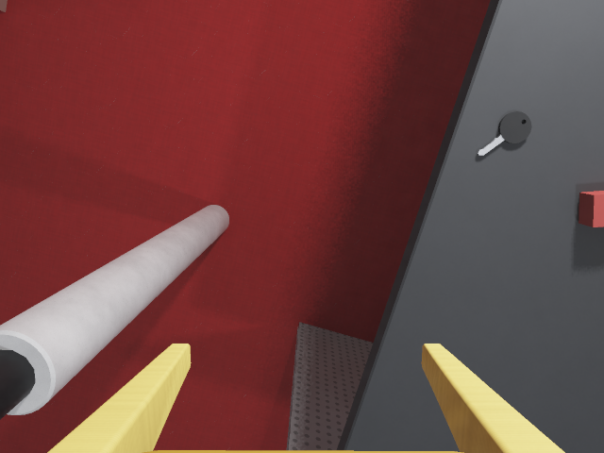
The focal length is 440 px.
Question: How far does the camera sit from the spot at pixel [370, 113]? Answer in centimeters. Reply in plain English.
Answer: Roughly 121.9 cm.

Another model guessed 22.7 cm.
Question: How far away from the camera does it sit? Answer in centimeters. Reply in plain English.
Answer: Its depth is about 121.9 cm.

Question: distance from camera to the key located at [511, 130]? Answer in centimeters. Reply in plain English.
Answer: 38 cm or so.

